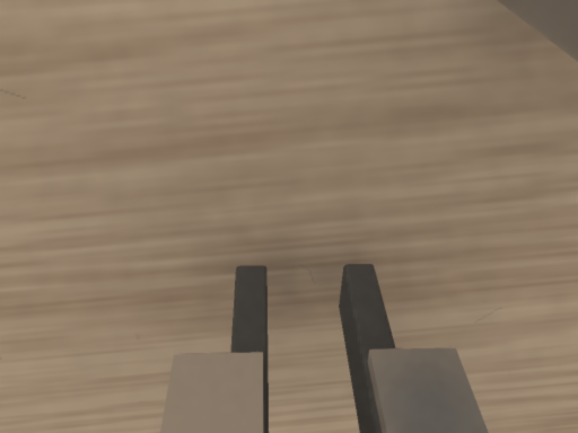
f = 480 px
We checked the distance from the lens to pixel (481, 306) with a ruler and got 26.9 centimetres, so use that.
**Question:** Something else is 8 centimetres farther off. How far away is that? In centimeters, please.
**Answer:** That comes to 34.9 centimetres.

